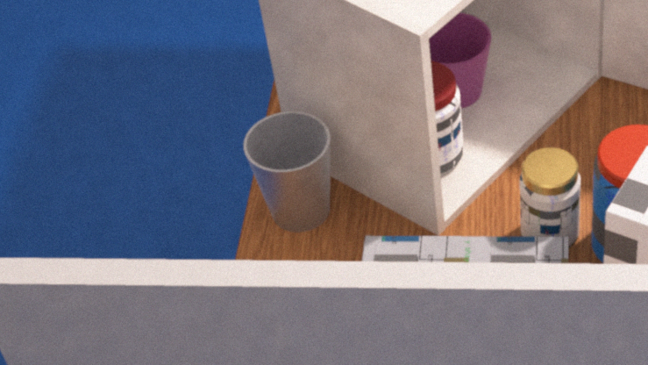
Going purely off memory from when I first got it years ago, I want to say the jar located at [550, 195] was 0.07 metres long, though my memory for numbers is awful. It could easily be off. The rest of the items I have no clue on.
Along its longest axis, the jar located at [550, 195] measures 0.09 metres.
